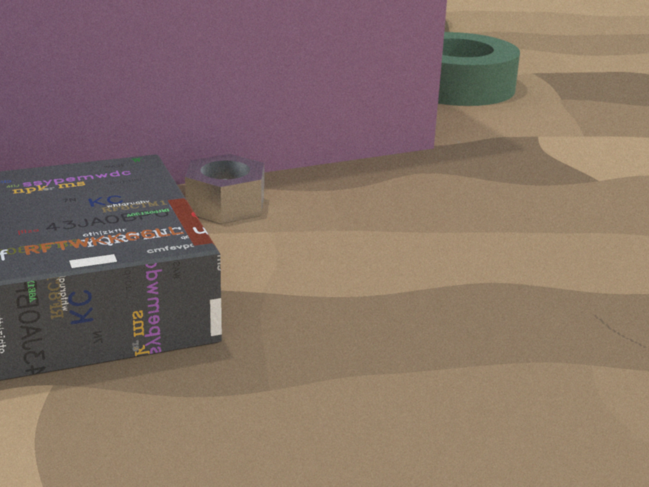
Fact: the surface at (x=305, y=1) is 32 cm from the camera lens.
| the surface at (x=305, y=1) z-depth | 32 cm |
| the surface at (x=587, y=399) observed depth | 23 cm |
